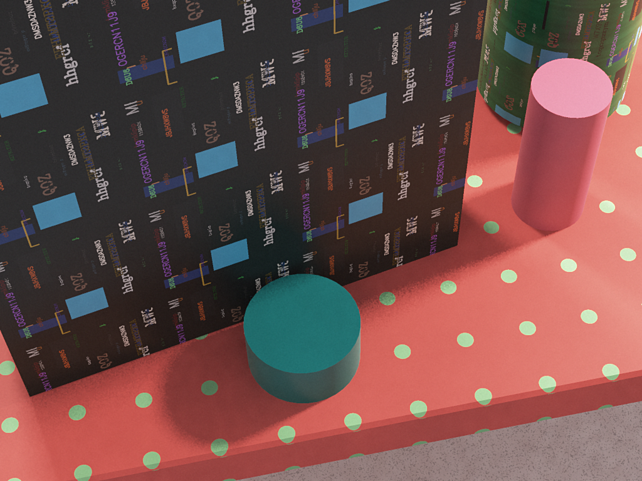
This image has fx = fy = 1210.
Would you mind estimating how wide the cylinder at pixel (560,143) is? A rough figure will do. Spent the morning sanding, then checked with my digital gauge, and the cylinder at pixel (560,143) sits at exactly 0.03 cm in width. I think there's been a mix-up: it looks like 0.03 meters, not 0.03 cm.
